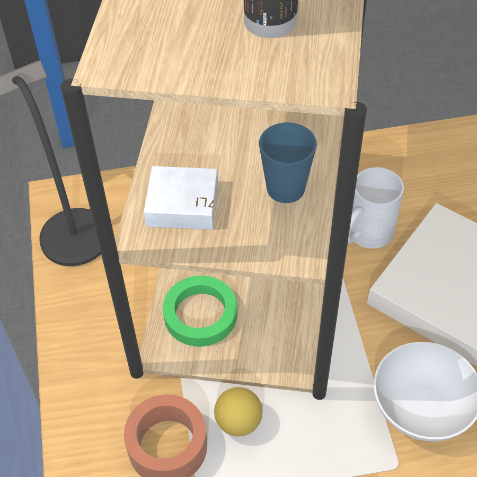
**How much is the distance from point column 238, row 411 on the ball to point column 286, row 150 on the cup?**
0.355 meters

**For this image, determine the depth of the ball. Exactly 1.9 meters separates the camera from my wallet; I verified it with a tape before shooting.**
1.142 meters

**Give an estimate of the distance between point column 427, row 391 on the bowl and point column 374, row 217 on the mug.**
0.276 meters

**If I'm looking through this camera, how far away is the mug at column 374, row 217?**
1.317 meters

